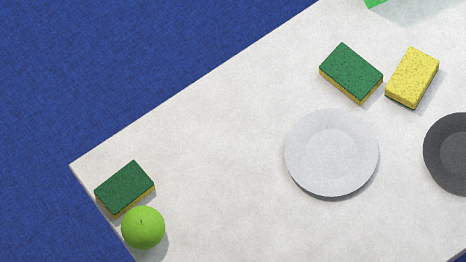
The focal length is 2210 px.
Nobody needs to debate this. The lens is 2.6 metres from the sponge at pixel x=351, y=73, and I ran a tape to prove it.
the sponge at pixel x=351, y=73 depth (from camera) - 2.6 metres.
